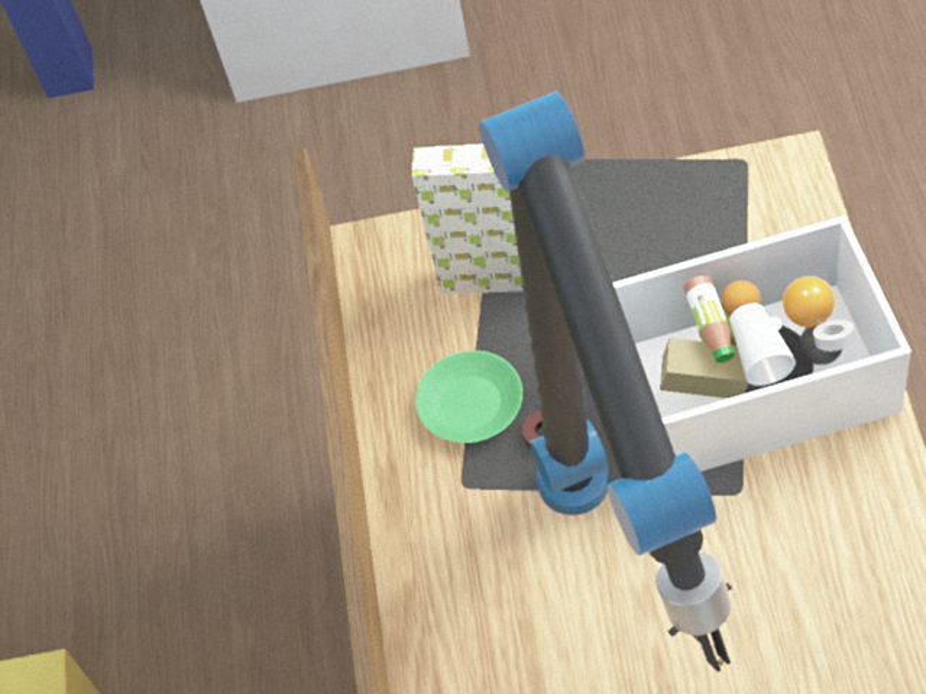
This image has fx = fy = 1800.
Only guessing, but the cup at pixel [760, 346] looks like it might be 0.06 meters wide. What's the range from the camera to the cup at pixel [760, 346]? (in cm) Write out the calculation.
Real span ≈ 6.5 cm
Edges: (739, 354), (779, 334)
Span in pixels = √((779 − 739)² + (354 − 334)²) = 45 px
Distance = focal length × real span ÷ span in pixels = 1800 × 6.5 ÷ 45 = 260.0 cm
